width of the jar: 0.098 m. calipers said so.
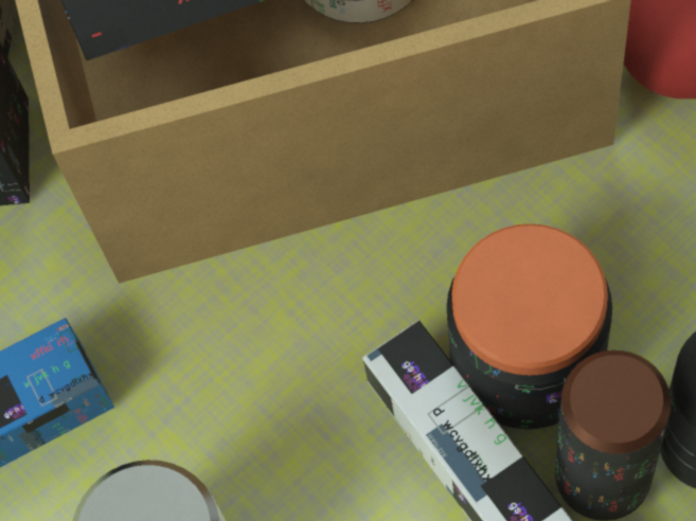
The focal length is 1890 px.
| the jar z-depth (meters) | 1.201 |
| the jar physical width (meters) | 0.098 |
